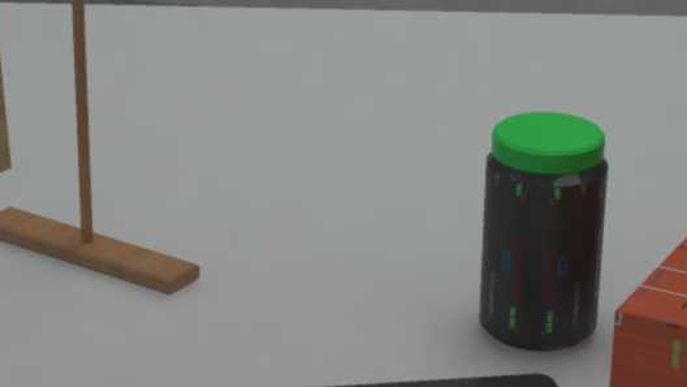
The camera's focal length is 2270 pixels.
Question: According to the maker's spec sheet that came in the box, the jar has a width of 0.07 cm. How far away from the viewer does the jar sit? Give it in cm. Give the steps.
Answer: 0.07 cm can't be right, so I'll go by the picture.
Actual size: about 7.1 cm
Opposite edges: (482, 229), (602, 234)
Size in the image = sqrt((602 - 482)^2 + (234 - 229)^2) = 120 px
Depth = focal length * actual size / size in the image = 2270 * 7.1 / 120 = 134.3 cm
